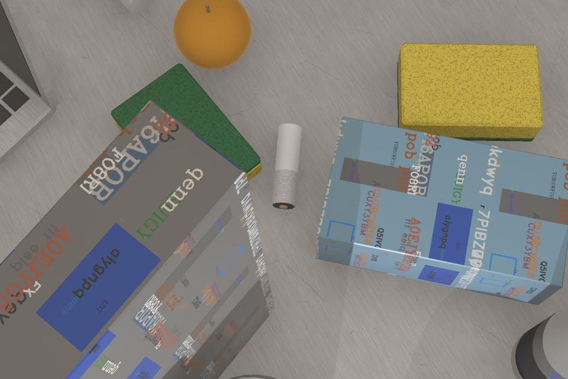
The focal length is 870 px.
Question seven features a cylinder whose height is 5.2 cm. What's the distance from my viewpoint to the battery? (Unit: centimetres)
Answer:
67 cm
